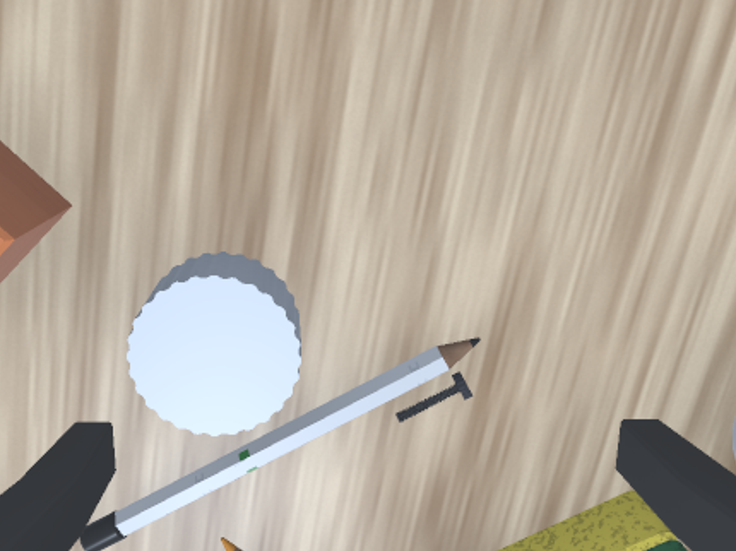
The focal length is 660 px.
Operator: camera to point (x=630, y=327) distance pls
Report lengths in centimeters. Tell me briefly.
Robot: Around 18.2 cm.
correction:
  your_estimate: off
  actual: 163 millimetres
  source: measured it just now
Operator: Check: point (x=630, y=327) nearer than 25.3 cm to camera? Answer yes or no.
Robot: yes
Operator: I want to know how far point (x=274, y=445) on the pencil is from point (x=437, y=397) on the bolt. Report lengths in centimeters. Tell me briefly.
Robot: I get 4 cm.
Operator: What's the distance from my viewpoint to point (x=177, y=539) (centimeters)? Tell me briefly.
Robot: 16.7 cm from the camera.
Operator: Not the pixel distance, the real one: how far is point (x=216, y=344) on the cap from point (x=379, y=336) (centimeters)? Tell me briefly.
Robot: 4.1 cm
